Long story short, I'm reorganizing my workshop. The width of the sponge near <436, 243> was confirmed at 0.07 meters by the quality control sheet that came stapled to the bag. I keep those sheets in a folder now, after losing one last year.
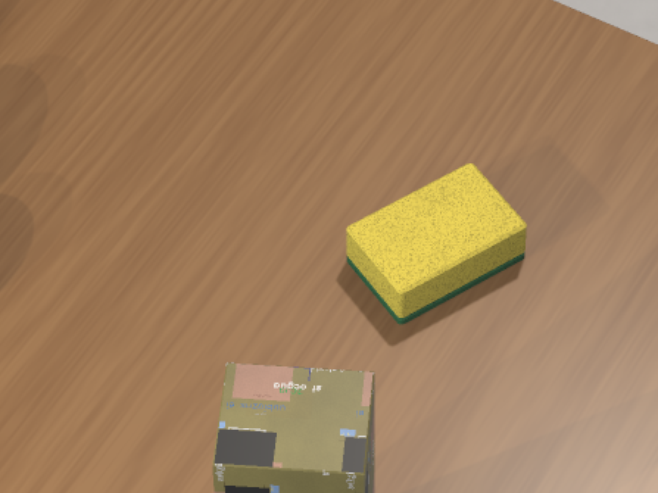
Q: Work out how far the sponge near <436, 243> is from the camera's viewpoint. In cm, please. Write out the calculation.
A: Real size ~ 7.0 cm (given)
Edge pixels: (411, 195), (463, 291)
Size in the image = sqrt((463 - 411)**2 + (291 - 195)**2) = 109 px
Focal length ~ 3060 px
Depth = focal length * real size / size in the image = 3060 * 7.0 / 109 = 196.5 cm
